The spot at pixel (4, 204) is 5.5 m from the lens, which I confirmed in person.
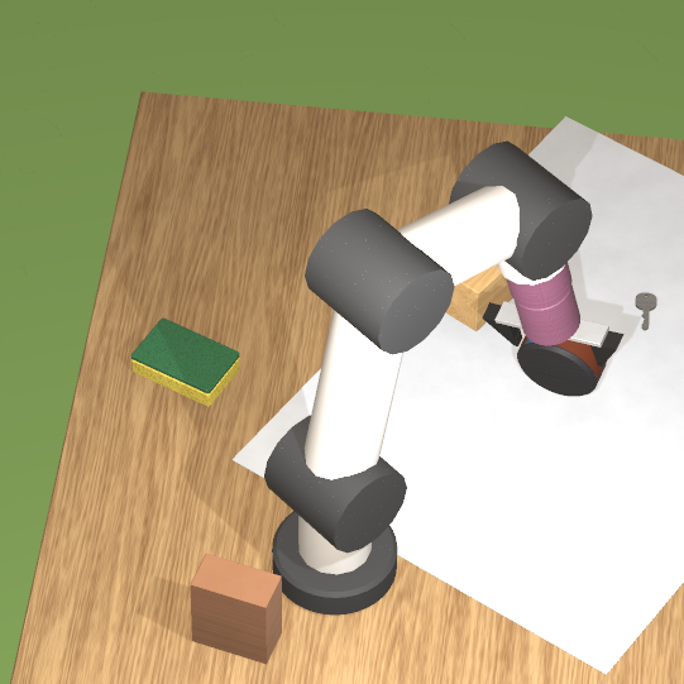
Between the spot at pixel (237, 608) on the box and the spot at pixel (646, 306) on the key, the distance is 0.7 m.
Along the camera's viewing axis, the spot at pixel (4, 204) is 5.5 m out.
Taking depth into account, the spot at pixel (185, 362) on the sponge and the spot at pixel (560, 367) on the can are 0.4 m apart.
